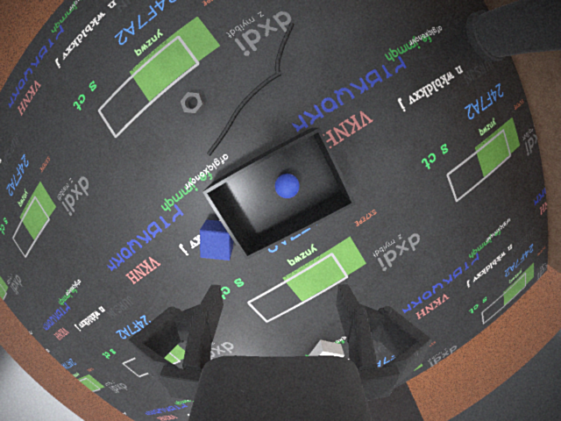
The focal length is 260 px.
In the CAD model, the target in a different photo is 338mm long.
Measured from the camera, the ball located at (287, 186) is 314mm away.
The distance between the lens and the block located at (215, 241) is 326mm.
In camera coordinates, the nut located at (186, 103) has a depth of 300mm.
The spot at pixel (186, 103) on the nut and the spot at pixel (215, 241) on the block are 181mm apart.
